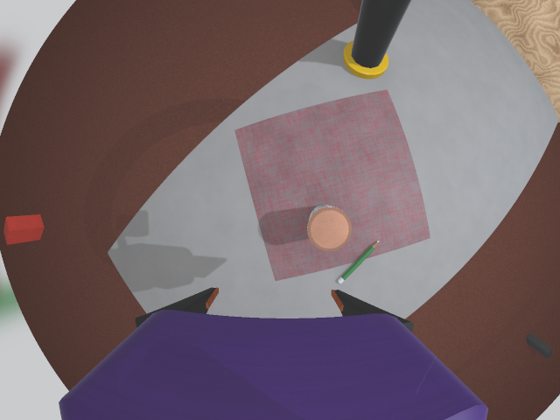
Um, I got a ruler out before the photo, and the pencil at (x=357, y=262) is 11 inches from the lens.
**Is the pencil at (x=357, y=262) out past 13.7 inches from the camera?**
No

